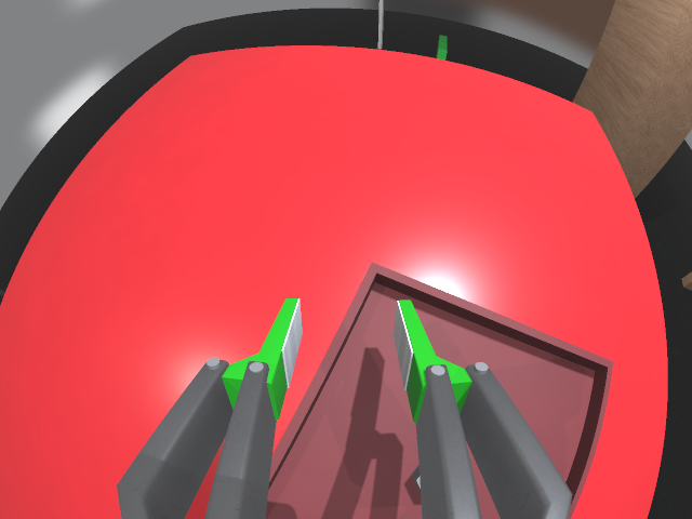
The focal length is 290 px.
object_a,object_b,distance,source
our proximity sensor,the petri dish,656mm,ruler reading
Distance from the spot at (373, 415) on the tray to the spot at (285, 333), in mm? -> 78mm.
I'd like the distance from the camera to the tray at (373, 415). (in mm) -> 141mm.
